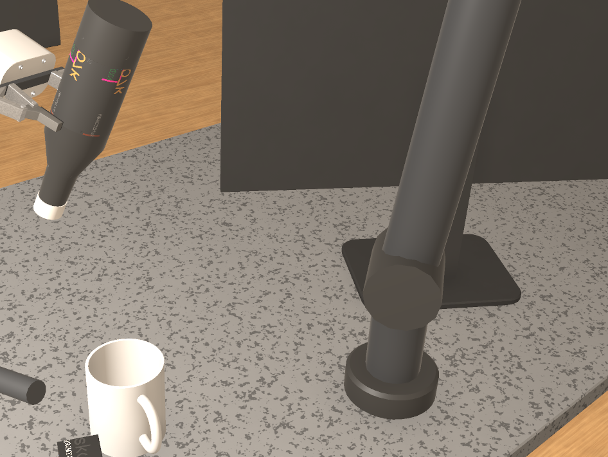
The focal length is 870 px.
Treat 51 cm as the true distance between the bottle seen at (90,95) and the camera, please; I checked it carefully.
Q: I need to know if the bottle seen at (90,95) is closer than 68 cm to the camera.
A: Yes
